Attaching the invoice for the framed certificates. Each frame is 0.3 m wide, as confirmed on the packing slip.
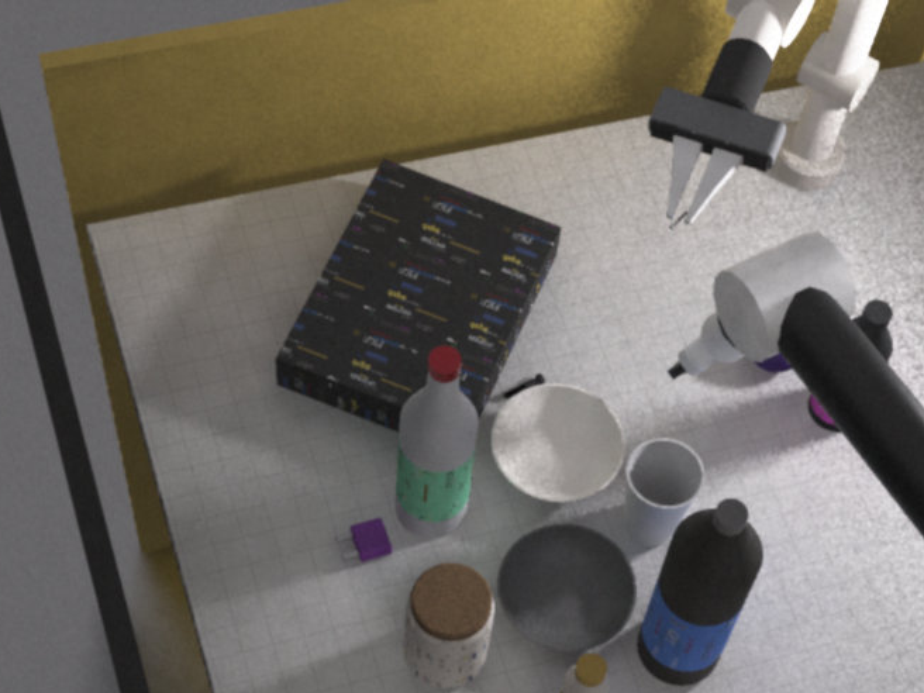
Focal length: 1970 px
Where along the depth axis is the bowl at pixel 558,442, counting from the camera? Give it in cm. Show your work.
True size ≈ 13.8 cm
Opposite edges: (512, 397), (603, 487)
Size in pixels = √((603 − 512)² + (487 − 397)²) = 128 px
Depth = focal length × true size / size in pixels = 1970 × 13.8 / 128 = 212.4 cm
